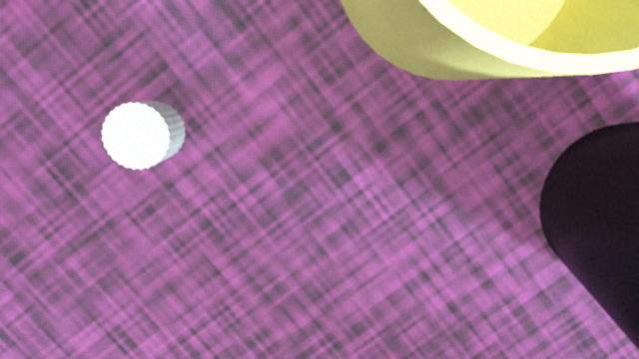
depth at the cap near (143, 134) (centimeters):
14.2
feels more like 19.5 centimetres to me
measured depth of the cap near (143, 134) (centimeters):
14.2
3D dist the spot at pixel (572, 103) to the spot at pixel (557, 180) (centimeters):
2.7
